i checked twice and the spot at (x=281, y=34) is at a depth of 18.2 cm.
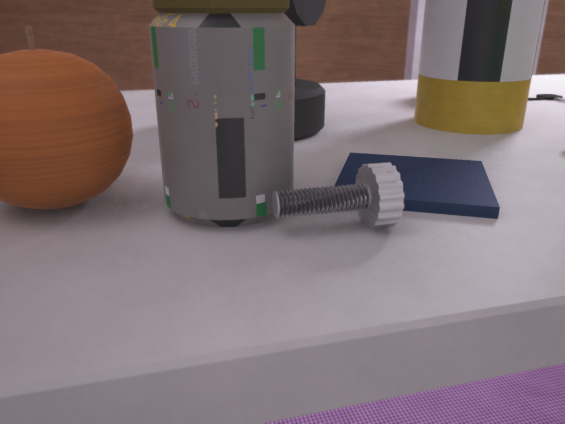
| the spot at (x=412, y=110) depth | 43.2 cm |
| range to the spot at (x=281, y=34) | 18.2 cm |
